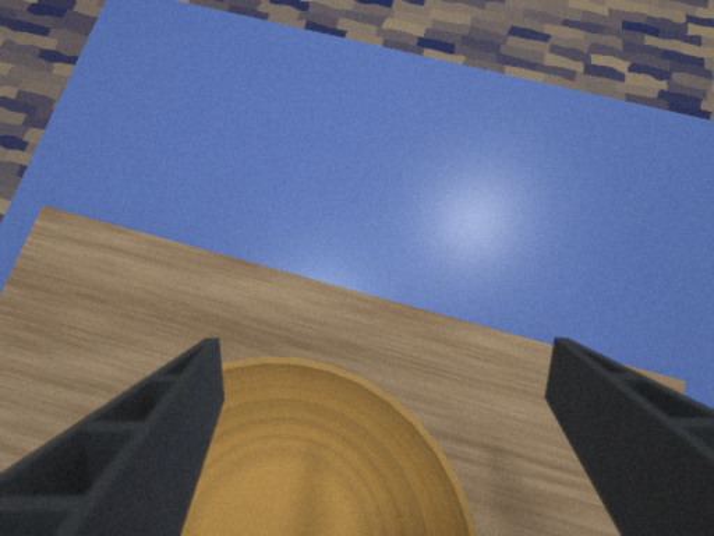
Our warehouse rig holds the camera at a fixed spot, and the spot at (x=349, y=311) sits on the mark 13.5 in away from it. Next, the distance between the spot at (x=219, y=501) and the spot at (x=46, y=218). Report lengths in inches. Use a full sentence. The 3D distance between the spot at (x=219, y=501) and the spot at (x=46, y=218) comes to 9.6 in.
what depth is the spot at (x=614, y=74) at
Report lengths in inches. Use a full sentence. The camera sees the spot at (x=614, y=74) at a depth of 52.7 in.
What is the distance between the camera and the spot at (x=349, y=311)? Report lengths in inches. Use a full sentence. Seen from the camera, the spot at (x=349, y=311) lies at a depth of 13.5 in.
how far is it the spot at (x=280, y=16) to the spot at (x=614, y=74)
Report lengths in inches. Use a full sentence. Taking depth into account, the spot at (x=280, y=16) and the spot at (x=614, y=74) are 37.9 in apart.
